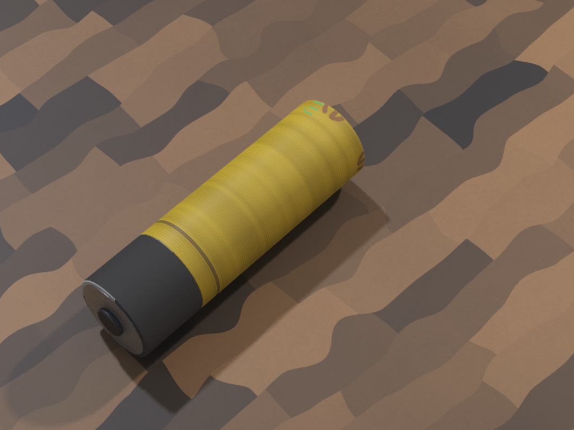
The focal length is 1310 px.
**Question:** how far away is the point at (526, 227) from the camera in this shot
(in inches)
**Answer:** 12.2 inches, roughly.

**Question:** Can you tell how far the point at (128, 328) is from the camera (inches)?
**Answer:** About 10.9 inches from the camera.

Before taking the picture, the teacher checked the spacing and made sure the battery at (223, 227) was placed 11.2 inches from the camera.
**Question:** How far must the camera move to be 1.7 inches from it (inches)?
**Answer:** Going by the figure you gave, it's 9.5 inches.

